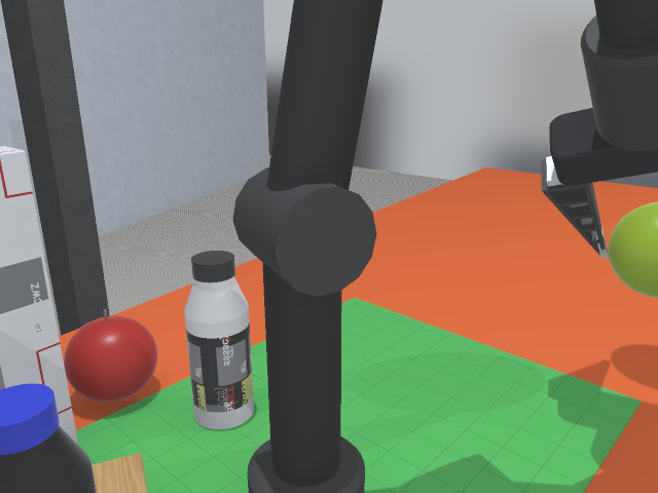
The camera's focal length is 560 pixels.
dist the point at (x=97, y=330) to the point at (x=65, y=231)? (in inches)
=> 62.5 inches
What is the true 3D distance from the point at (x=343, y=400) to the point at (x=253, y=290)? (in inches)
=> 9.6 inches
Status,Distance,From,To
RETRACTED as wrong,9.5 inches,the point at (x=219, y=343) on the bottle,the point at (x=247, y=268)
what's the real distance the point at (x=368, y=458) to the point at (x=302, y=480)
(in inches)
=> 3.4 inches
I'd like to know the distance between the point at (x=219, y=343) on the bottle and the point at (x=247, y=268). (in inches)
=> 13.3 inches
